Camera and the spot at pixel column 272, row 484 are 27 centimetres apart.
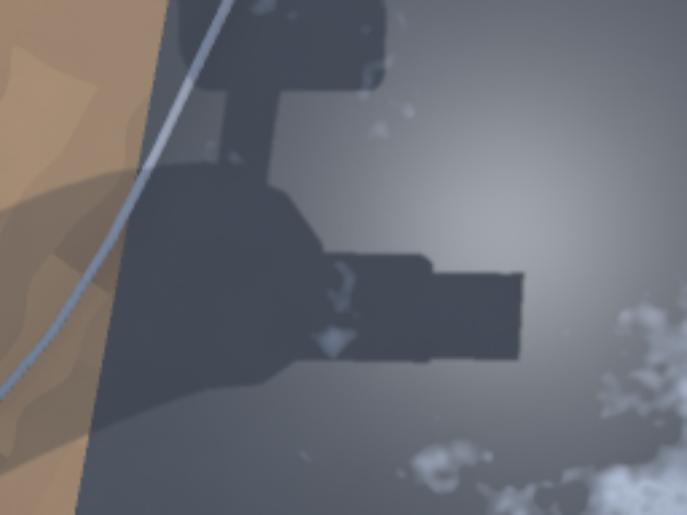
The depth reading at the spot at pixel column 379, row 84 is 24.5 centimetres.
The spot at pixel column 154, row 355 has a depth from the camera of 26.7 centimetres.
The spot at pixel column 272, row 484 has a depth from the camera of 27 centimetres.
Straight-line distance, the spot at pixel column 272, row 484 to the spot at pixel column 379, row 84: 15 centimetres.
